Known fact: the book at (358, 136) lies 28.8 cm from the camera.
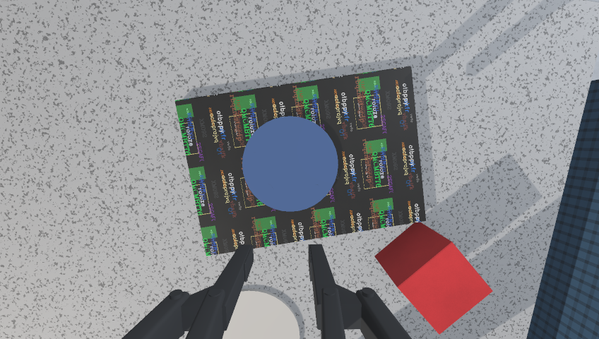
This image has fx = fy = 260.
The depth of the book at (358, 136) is 28.8 cm.
